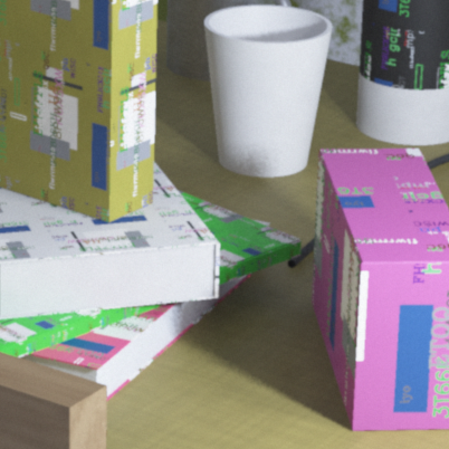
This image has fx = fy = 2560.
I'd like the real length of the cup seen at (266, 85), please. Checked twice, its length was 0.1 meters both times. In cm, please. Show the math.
True span = 10.0 cm (from the question)
No estimate is needed, so the answer is 10.0 cm.
